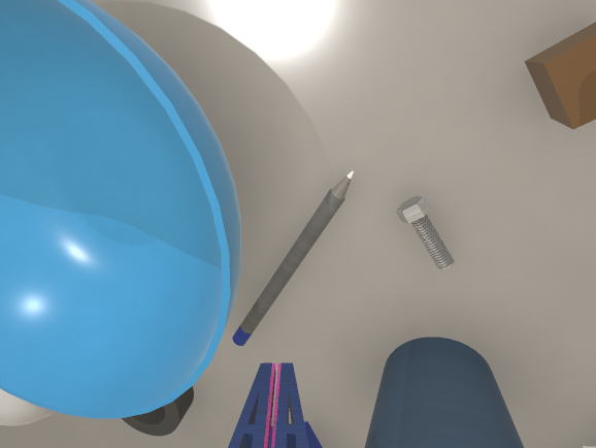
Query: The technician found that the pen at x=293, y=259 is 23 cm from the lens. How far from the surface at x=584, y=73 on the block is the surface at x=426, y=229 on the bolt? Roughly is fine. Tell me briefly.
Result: It comes to 9 cm.
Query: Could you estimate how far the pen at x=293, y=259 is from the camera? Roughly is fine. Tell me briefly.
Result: 23 cm from the camera.
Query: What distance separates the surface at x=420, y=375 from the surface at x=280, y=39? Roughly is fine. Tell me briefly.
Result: Straight line: 18 cm.
